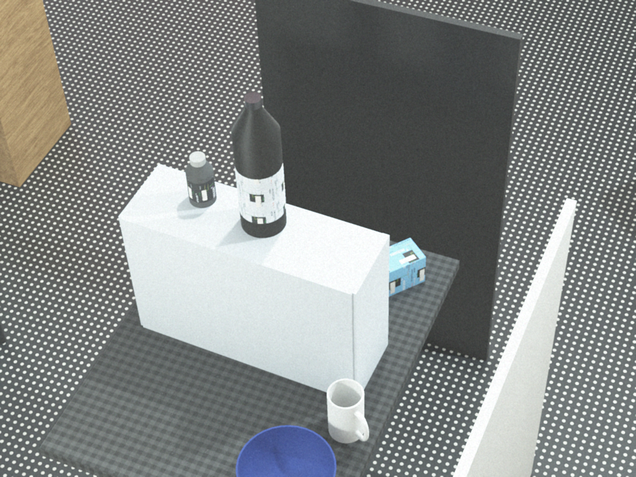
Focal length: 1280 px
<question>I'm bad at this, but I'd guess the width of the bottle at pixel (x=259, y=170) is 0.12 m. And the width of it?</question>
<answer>0.09 m</answer>
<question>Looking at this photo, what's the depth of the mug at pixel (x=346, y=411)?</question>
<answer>2.41 m</answer>
